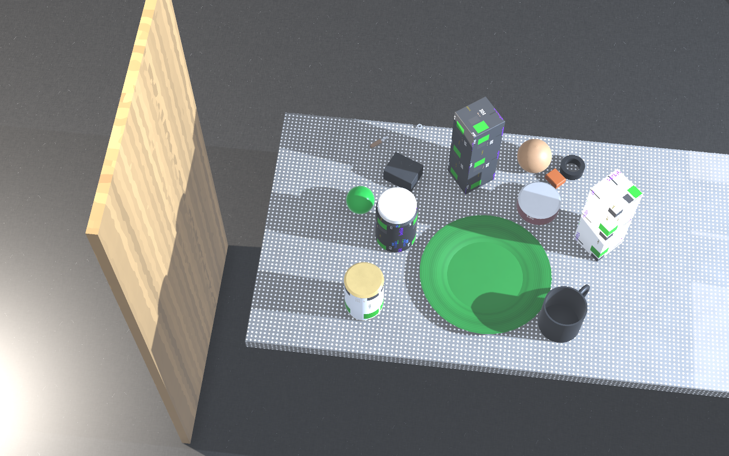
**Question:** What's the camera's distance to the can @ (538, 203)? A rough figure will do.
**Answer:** 2.3 m

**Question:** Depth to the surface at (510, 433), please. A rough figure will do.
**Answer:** 2.8 m

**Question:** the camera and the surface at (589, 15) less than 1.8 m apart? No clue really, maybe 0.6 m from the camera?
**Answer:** nope

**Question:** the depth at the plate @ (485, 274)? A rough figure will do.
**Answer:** 2.2 m

